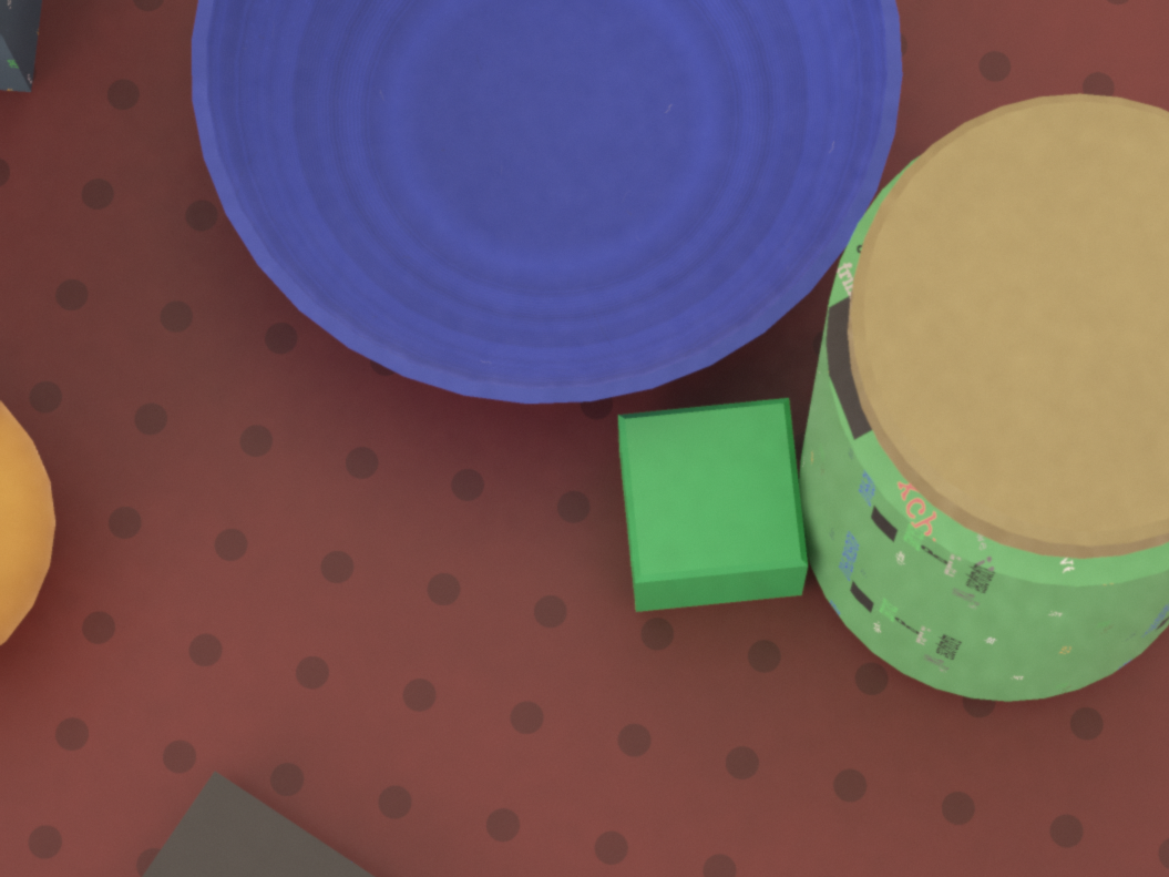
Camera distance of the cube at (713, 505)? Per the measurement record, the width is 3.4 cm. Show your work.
True size = 3.4 cm, as given
Edges: (627, 513), (798, 495)
Size in the image = sqrt((798 - 627)**2 + (513 - 495)**2) = 172 px
Focal length ~ 3690 px
Depth = focal length * true size / size in the image = 3690 * 3.4 / 172 = 72.9 cm
